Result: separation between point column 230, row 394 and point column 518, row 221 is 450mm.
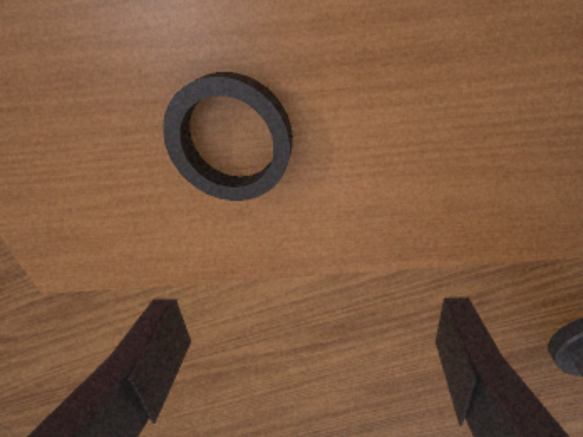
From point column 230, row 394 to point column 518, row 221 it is 450mm.
